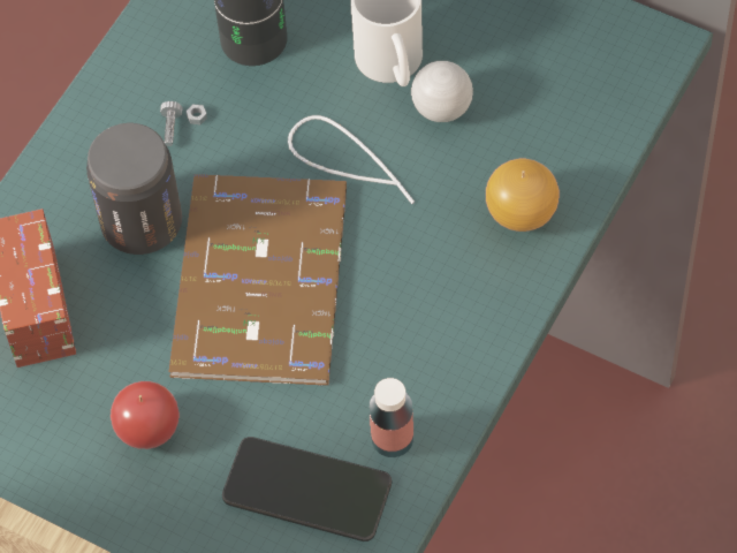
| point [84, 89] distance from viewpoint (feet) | 8.9 |
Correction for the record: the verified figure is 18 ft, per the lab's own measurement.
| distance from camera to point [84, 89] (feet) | 18 |
